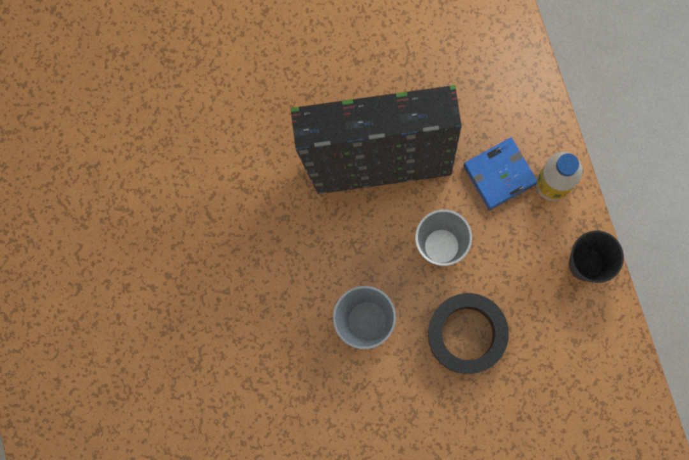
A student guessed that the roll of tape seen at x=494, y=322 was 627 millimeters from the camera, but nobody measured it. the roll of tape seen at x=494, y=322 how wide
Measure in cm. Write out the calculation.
Depth ~ 136.1 cm
Endpoints: (428, 333), (508, 333)
Size in the image = 508 - 428 = 80 px
Focal length ~ 950 px
Real size = depth * size in the image / focal length = 136.1 * 80 / 950 = 11.5 cm
